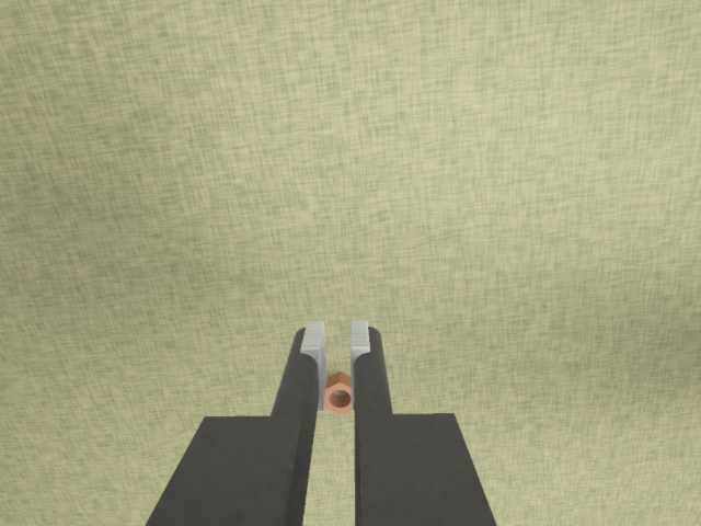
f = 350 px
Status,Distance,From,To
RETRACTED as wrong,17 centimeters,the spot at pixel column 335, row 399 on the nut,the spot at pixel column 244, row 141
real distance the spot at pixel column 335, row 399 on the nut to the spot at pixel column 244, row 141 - 19.7 centimeters
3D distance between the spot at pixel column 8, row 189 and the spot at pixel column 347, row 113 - 22.6 centimeters
